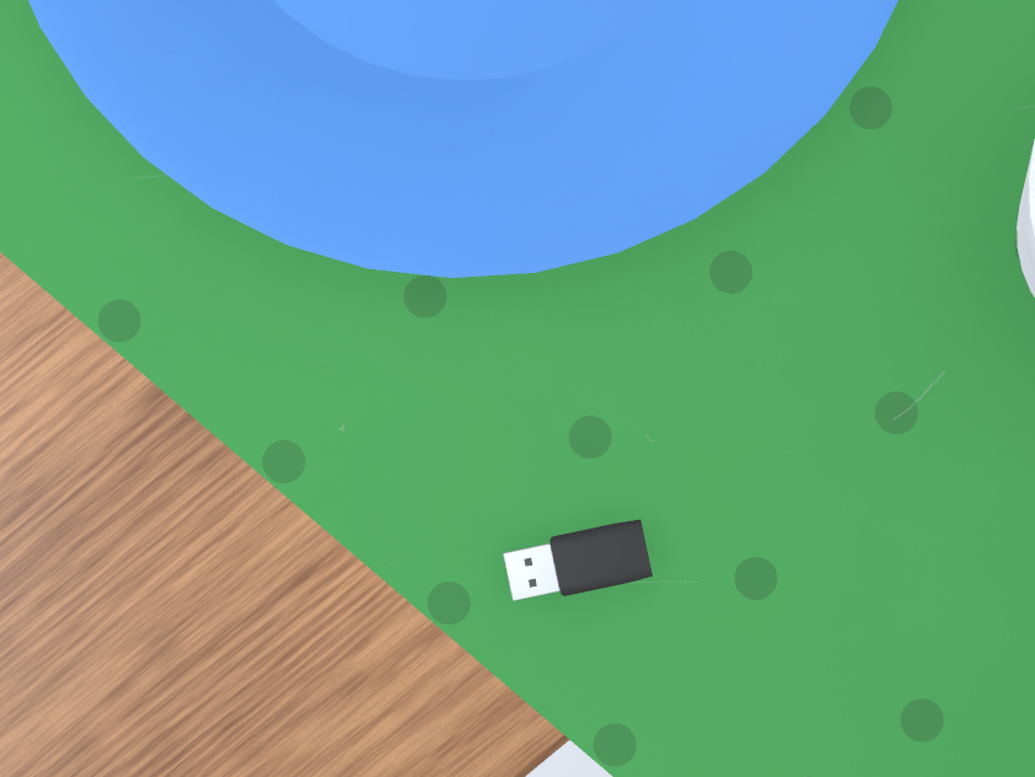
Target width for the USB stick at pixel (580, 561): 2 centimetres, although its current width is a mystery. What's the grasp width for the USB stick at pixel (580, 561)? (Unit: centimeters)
roughly 1.5 centimetres
